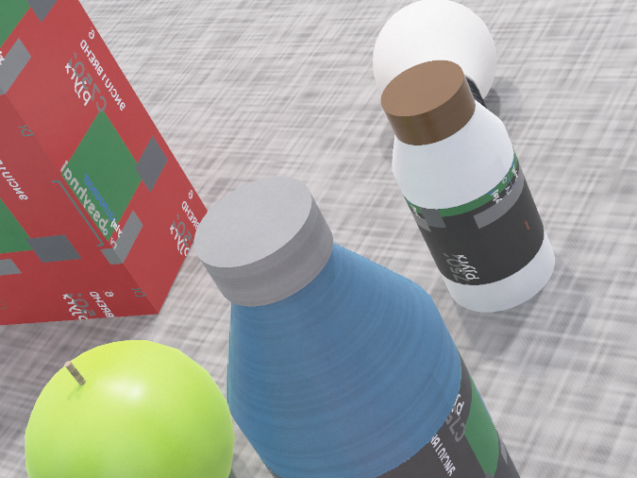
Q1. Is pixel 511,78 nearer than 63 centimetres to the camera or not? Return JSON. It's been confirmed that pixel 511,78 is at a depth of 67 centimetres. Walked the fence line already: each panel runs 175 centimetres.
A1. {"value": false}

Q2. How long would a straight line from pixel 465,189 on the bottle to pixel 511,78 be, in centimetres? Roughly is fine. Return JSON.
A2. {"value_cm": 19}

